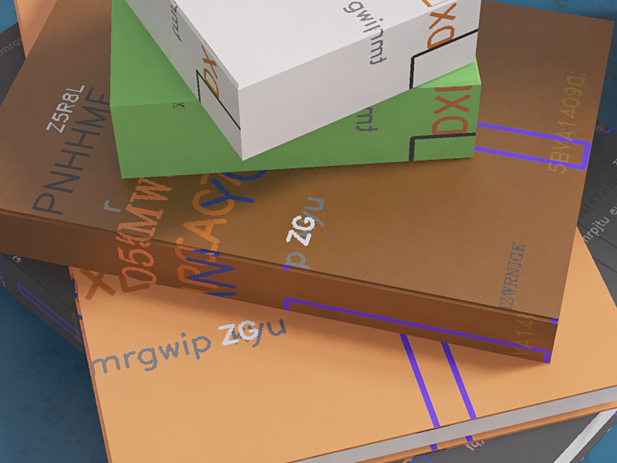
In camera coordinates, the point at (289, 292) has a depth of 42 cm.
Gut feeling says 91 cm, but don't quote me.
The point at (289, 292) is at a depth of 42 cm.
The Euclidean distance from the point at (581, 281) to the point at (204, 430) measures 12 cm.
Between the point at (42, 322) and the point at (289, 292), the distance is 9 cm.
